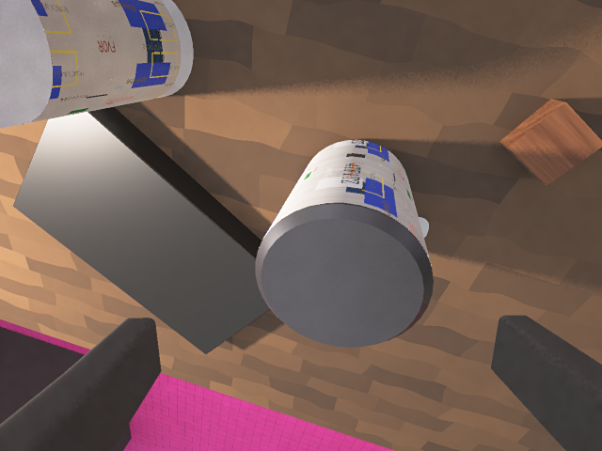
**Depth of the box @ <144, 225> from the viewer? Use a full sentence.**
Relative to the camera, the box @ <144, 225> sits at a depth of 24.5 centimeters.

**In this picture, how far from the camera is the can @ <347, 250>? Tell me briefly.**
The depth of the can @ <347, 250> is 11.8 centimeters.

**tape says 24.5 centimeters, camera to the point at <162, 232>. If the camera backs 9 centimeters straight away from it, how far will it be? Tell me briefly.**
Going by the figure you gave, it's 33.5 centimeters.

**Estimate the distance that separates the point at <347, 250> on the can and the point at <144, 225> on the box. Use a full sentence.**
In the real scene, the point at <347, 250> on the can and the point at <144, 225> on the box are separated by 19 centimeters, point to point.

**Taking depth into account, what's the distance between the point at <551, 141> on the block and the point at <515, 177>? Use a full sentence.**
From the point at <551, 141> on the block to the point at <515, 177> it is 3.1 centimeters.

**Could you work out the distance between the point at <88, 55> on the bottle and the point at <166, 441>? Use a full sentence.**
The vector from the point at <88, 55> on the bottle to the point at <166, 441> has a length of 224.8 centimeters.

